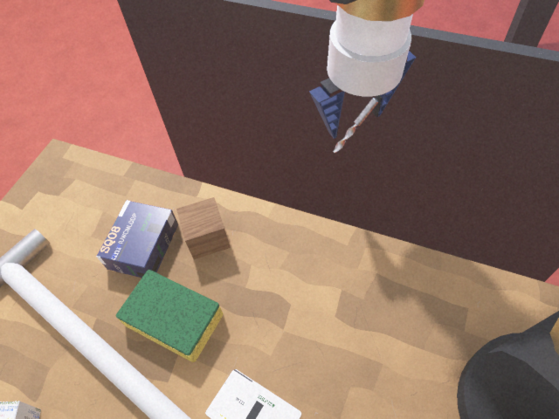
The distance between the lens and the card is 48.9 centimeters.
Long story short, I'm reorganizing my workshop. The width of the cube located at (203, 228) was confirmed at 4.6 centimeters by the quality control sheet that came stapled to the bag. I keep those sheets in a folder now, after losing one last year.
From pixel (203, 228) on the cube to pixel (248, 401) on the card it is 19.5 centimeters.
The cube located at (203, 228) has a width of 4.6 centimeters.
